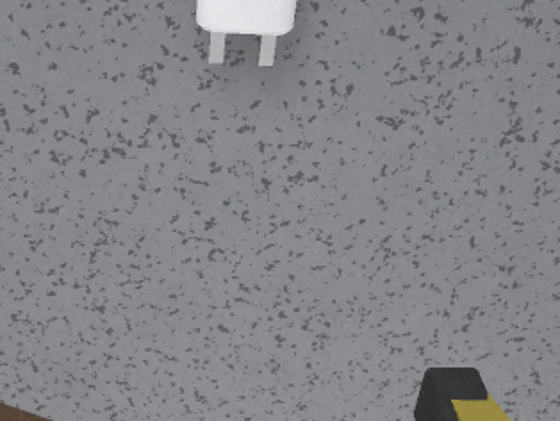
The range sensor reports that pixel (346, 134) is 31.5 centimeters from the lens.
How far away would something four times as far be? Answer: 126 centimeters.
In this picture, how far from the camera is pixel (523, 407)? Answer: ~42.9 centimeters.
